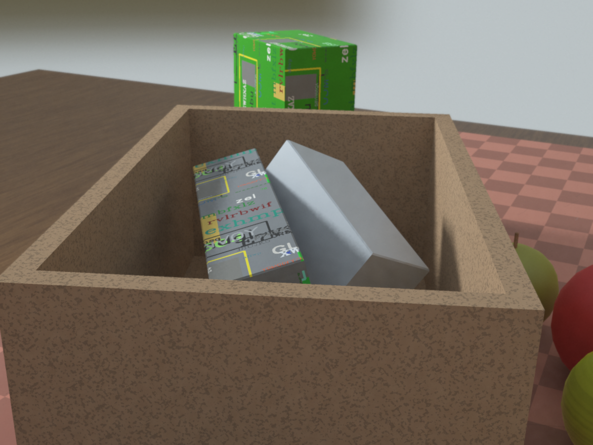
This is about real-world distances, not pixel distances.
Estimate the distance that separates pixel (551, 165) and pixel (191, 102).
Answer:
roughly 458.7 cm
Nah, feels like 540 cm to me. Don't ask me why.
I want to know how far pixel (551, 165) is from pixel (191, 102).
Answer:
approx 458.7 cm
